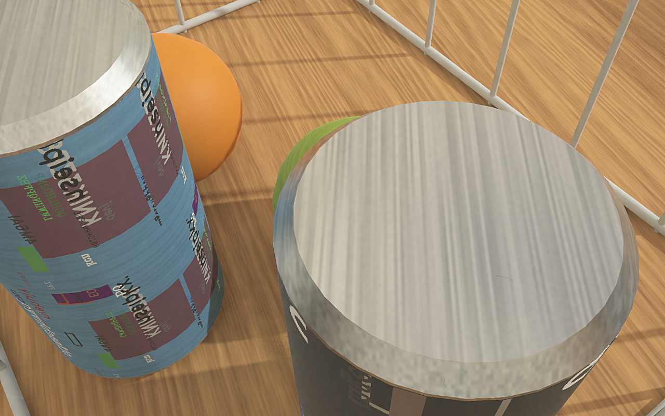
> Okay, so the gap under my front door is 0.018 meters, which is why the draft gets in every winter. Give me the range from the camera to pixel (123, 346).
0.195 meters
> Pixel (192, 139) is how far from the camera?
0.235 meters
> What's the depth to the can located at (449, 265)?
0.101 meters
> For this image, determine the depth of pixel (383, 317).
0.096 meters
